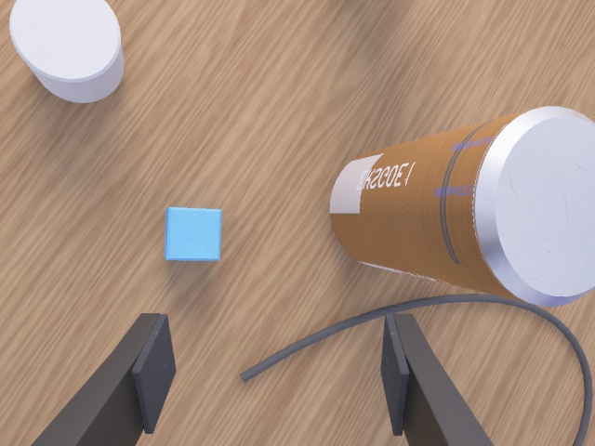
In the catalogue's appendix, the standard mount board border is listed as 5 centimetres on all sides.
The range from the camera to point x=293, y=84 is 24.2 centimetres.
